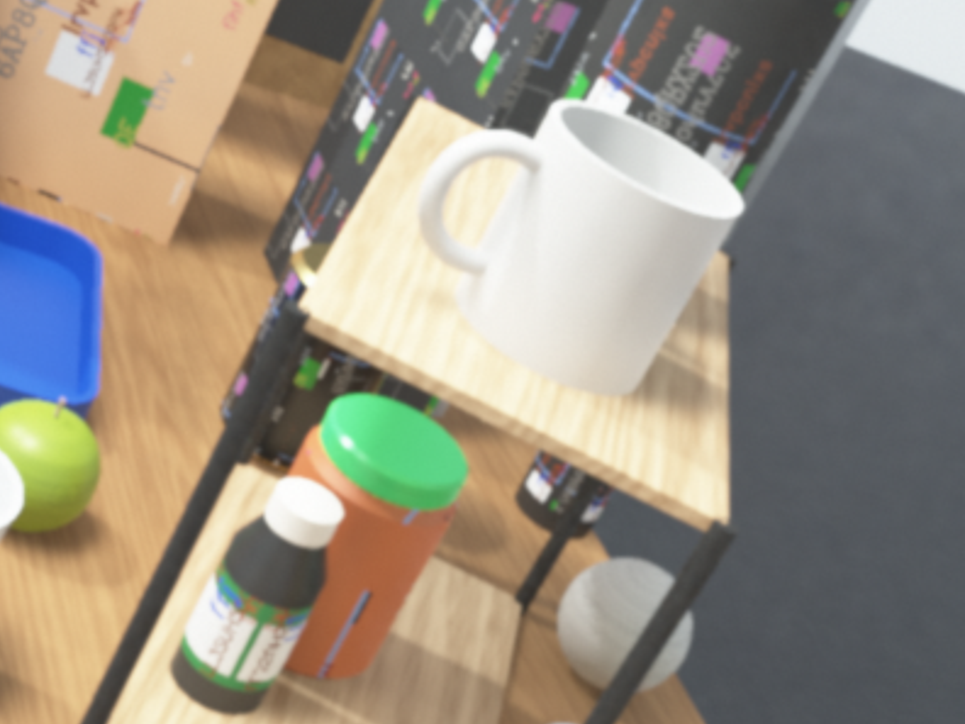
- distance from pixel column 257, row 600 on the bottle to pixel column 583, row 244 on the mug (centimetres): 22.3
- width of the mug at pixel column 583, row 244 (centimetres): 10.6
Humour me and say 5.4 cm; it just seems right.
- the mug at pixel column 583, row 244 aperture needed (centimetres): 10.6
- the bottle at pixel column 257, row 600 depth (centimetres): 80.4
